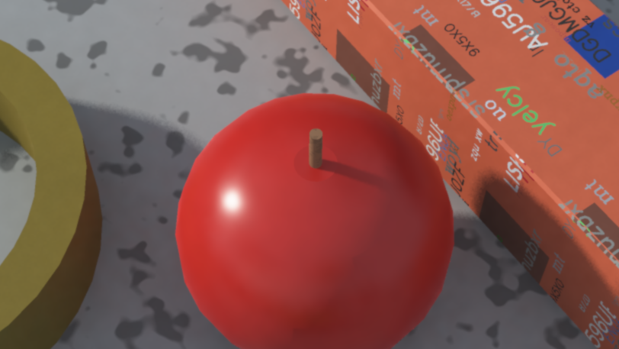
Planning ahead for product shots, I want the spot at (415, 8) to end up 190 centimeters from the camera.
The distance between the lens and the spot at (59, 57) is 31 centimeters.
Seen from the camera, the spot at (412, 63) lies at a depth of 27.1 centimeters.
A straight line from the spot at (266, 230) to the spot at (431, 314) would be 6.4 centimeters long.
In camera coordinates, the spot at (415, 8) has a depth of 27.4 centimeters.
